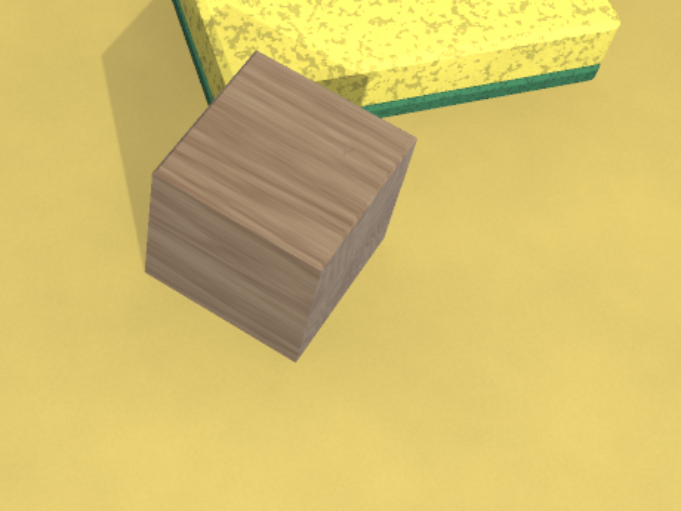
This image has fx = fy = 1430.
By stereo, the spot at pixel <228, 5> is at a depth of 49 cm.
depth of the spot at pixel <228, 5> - 49 cm
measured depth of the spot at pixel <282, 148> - 43 cm
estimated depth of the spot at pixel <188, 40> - 51 cm
